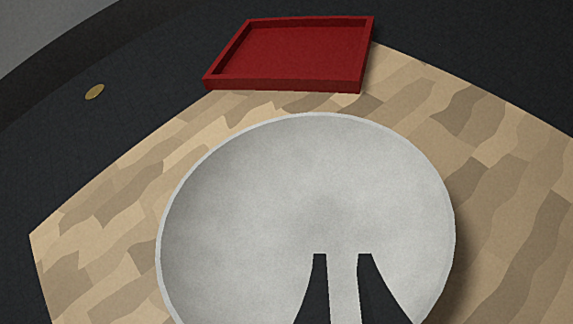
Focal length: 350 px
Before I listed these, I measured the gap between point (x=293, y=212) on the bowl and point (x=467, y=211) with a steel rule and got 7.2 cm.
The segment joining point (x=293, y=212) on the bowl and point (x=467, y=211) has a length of 7.2 cm.
